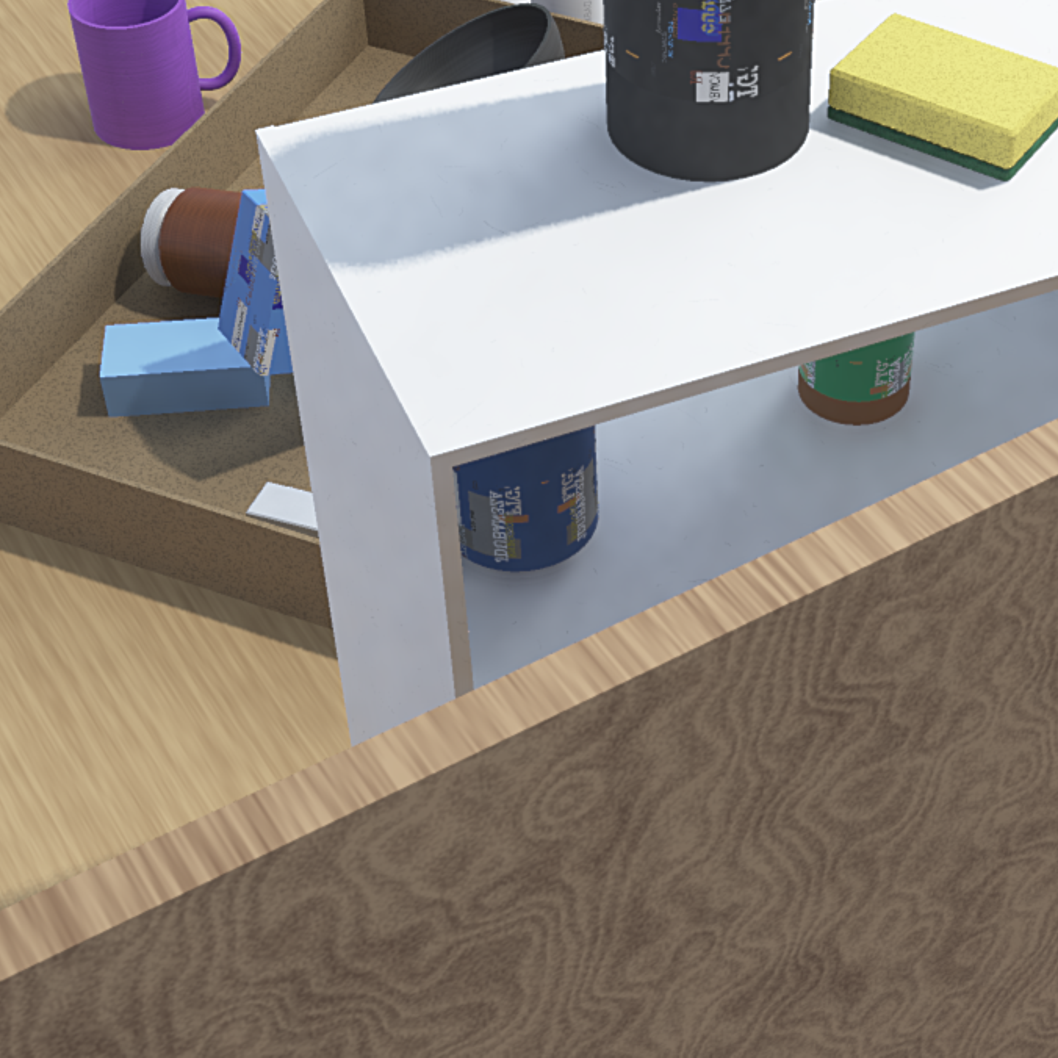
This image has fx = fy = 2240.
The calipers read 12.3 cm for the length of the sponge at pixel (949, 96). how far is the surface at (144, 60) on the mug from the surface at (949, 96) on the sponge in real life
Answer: 124 cm
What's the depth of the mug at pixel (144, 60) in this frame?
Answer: 221.6 cm
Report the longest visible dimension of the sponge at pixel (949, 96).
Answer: 12.3 cm
